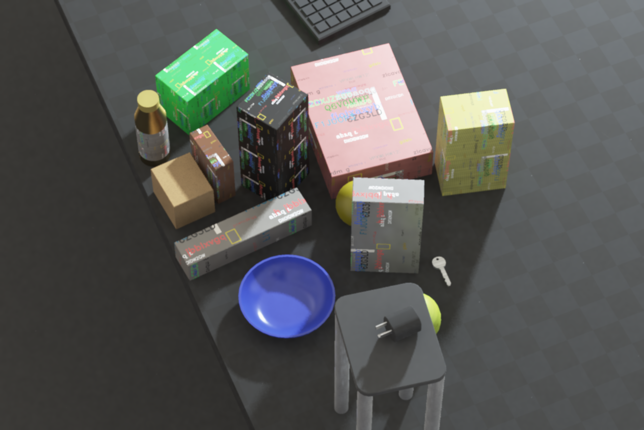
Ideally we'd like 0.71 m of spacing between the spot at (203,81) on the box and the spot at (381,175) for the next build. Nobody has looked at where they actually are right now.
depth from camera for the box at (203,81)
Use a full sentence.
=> The box at (203,81) is at a depth of 2.79 m.
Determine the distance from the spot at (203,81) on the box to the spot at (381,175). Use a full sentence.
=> The distance from the spot at (203,81) on the box to the spot at (381,175) is 0.29 m.
